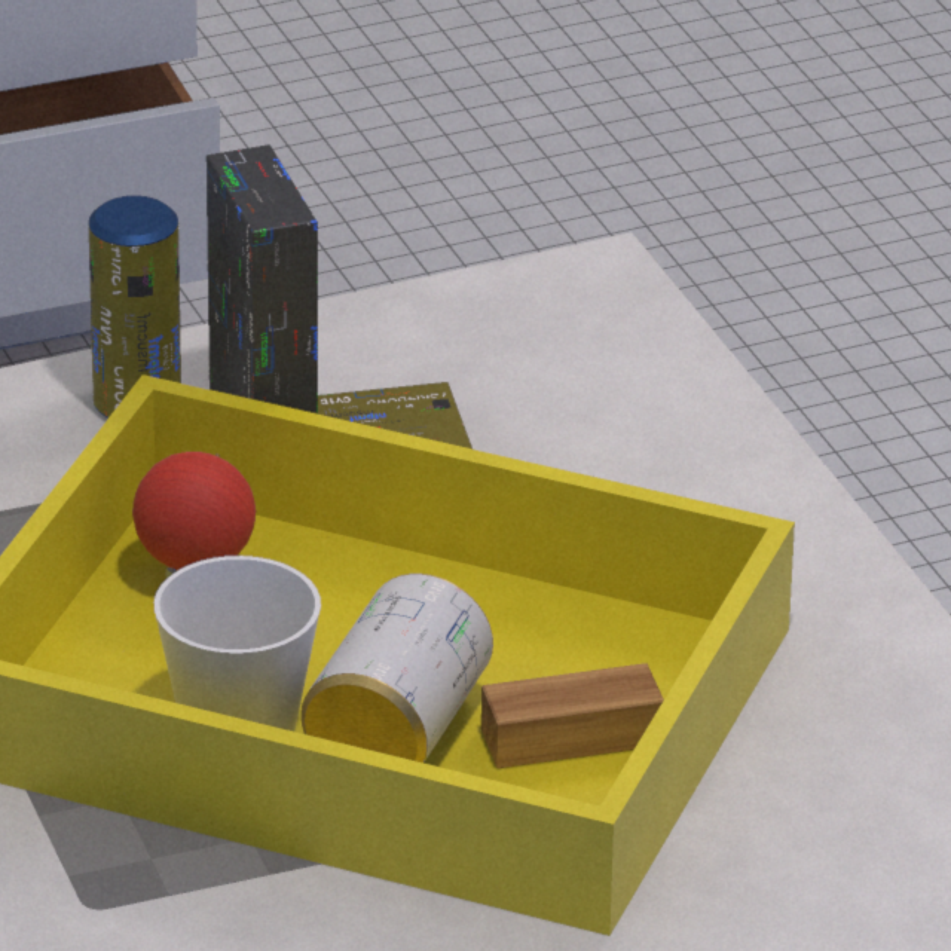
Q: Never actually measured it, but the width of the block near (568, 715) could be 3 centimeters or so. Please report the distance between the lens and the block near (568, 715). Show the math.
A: Actual span ~ 4.7 cm
Endpoints: (567, 673), (578, 757)
Span in the image = sqrt((578 - 567)**2 + (757 - 673)**2) = 85 px
Focal length ~ 6000 px
Distance from the camera = focal length * actual span / span in the image = 6000 * 4.7 / 85 = 331.8 cm
